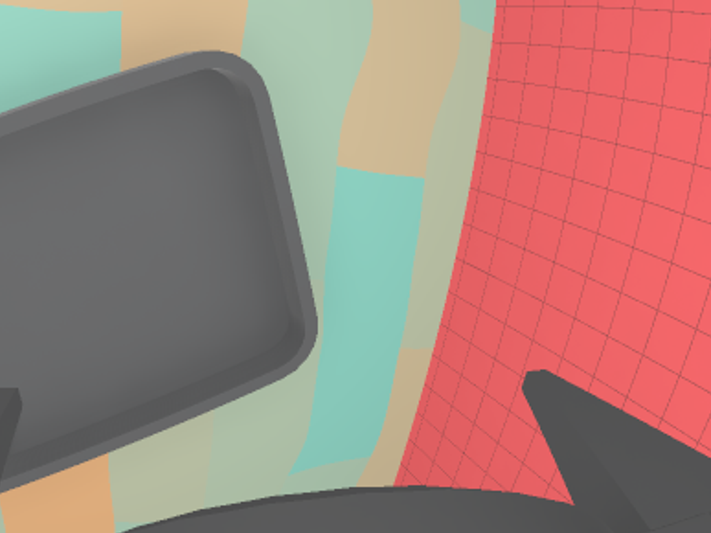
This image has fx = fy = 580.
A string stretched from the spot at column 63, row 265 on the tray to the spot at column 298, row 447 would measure 17.7 cm.
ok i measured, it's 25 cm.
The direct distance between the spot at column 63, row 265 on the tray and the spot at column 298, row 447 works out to 25 cm.
